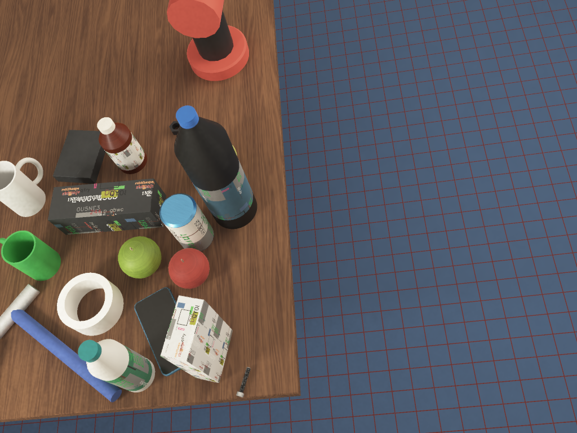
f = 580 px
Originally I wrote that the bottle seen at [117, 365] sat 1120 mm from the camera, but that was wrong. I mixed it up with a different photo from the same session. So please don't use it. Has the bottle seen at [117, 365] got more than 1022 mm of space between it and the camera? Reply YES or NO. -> NO
